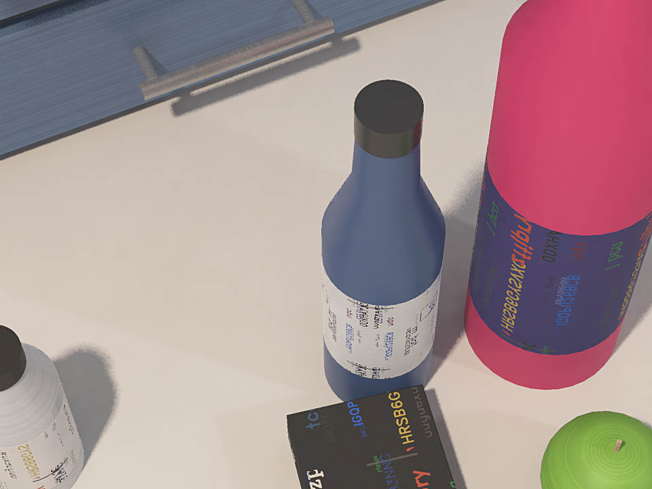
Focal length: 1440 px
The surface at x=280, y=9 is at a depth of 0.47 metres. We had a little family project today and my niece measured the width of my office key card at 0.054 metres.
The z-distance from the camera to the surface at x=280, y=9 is 0.47 metres.
